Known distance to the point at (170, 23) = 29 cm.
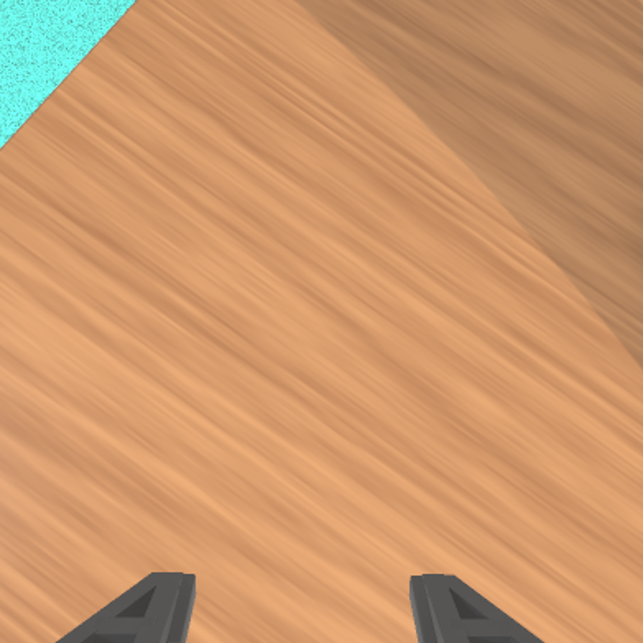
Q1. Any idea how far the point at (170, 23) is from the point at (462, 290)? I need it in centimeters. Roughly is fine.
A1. Between the point at (170, 23) and the point at (462, 290), the distance is 15 cm.

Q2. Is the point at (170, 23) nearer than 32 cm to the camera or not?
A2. yep

